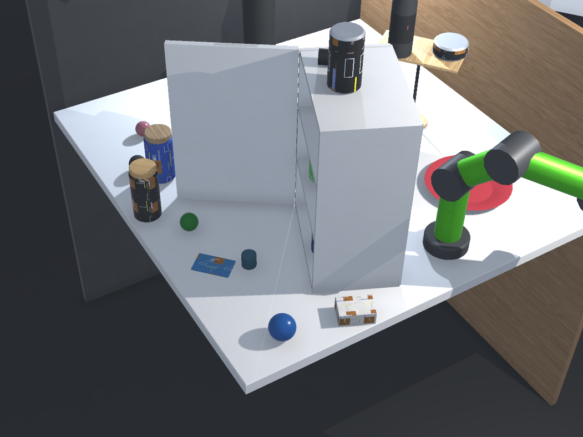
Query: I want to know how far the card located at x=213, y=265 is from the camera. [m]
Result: 1.96 meters
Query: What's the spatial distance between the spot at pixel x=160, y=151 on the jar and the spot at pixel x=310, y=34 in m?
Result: 0.81 meters
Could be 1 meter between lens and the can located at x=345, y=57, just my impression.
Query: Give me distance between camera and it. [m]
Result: 1.65 meters
